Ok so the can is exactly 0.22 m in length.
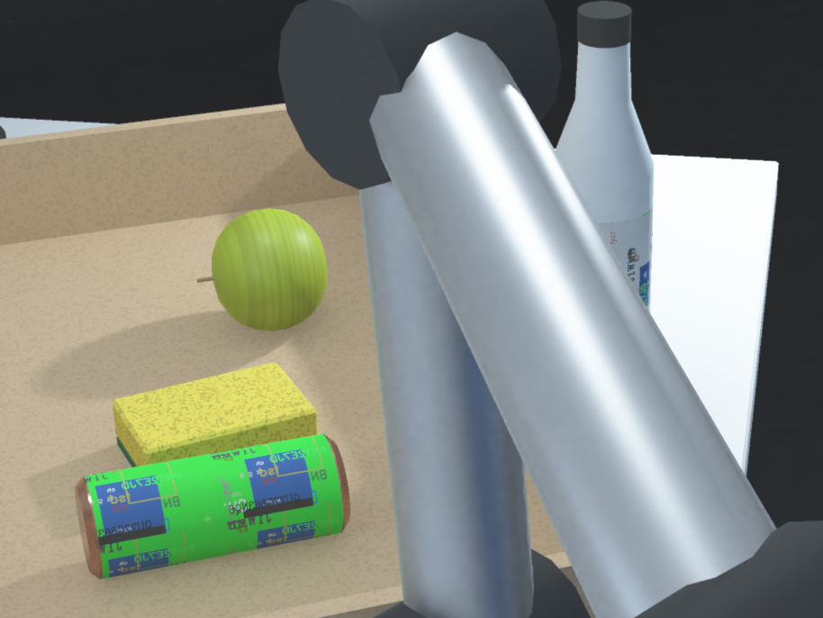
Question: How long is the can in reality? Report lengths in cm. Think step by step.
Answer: Physical size = 22.0 cm (as stated)
There's nothing to calculate: the length is 22.0 cm.
